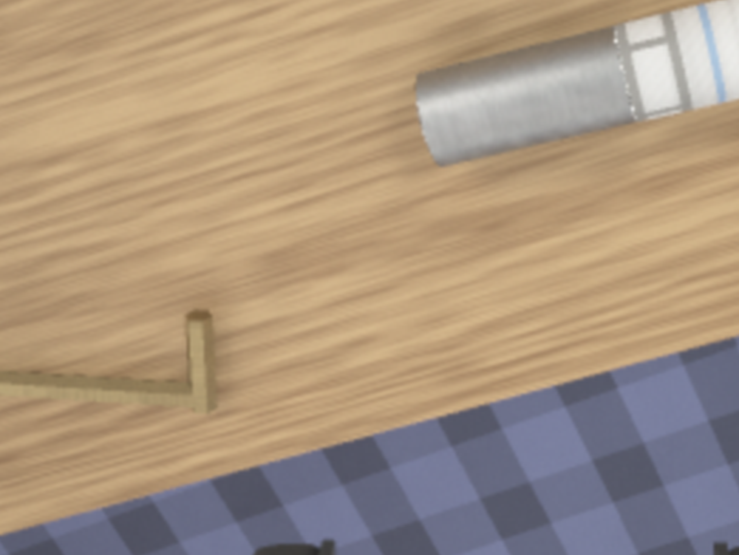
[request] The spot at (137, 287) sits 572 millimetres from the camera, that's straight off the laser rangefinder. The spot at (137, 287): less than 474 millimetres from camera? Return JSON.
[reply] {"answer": false}
